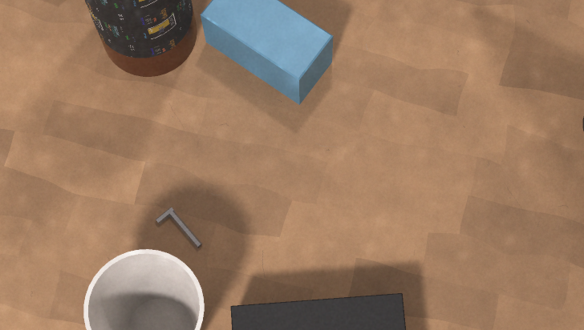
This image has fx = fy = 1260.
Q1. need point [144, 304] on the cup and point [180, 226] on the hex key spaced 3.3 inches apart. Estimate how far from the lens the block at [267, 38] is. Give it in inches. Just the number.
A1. 37.1

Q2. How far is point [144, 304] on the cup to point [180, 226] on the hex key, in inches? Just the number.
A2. 2.6

